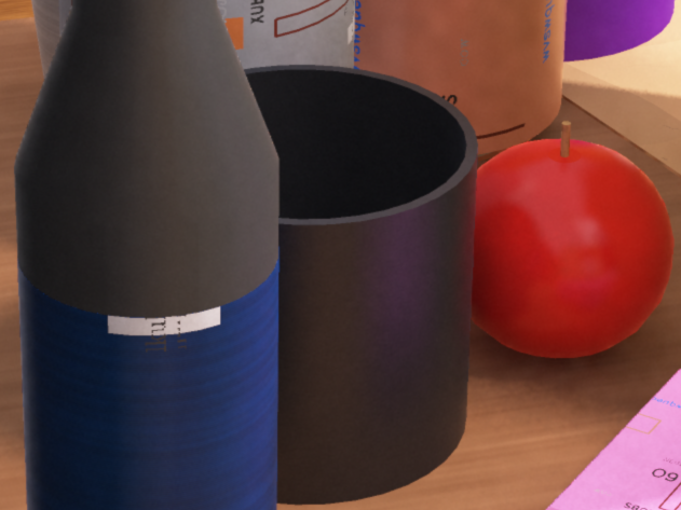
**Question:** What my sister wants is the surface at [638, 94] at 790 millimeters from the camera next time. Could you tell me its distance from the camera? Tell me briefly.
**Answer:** Approximately 1061 millimeters.

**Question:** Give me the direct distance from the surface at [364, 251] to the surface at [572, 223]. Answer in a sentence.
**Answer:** It comes to 89 millimeters.

